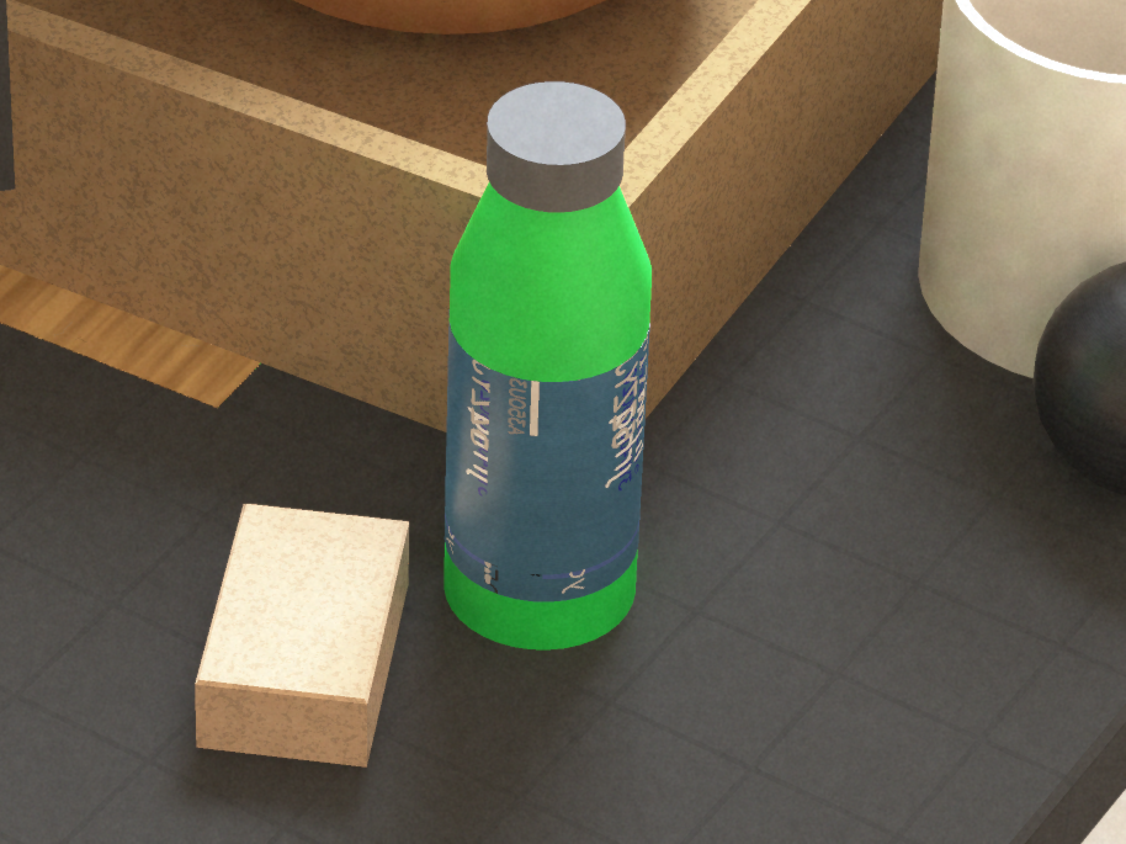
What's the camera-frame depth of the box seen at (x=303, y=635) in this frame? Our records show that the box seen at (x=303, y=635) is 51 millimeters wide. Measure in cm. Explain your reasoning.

Real size = 5.1 cm (as stated)
Opposite edges: (214, 614), (391, 654)
Apparent size = sqrt((391 - 214)^2 + (654 - 614)^2) = 181 px
Focal length: about 5190 px
Distance = focal length * real size / apparent size = 5190 * 5.1 / 181 = 146.2 cm
